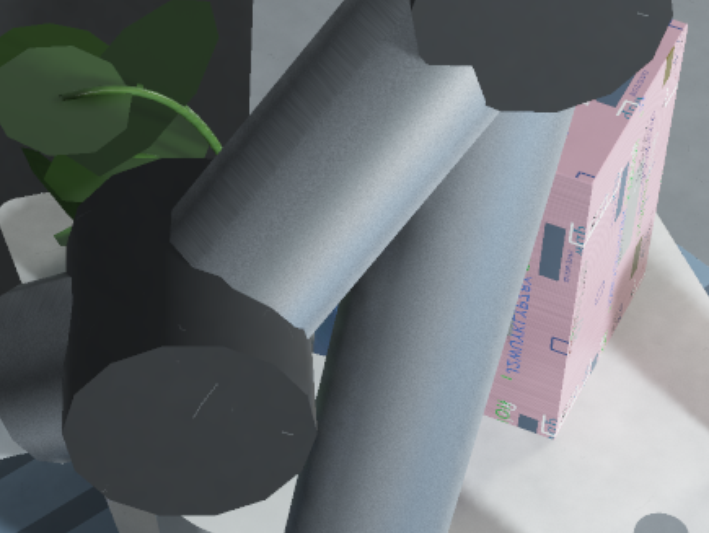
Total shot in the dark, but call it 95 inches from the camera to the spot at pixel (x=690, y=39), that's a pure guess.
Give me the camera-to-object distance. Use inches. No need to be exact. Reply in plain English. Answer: Maybe 128 inches.
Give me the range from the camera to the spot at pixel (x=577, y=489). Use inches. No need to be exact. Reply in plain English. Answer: The depth is 67 inches.
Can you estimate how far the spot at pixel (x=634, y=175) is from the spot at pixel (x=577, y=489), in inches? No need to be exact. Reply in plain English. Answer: About 8 inches.
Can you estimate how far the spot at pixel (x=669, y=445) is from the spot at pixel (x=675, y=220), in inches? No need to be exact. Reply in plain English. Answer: I'd say 52 inches.
